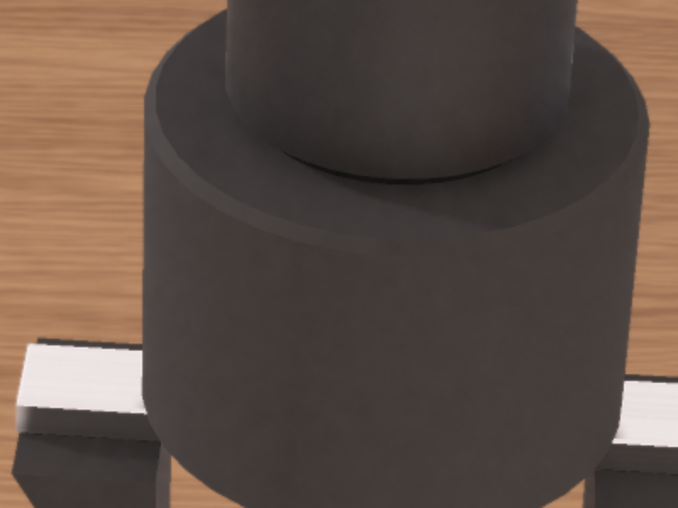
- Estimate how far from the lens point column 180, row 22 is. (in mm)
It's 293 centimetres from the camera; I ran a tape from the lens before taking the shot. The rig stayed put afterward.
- 2930 millimeters.
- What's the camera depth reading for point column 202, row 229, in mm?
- 505 millimeters.
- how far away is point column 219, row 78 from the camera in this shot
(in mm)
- 524 millimeters.
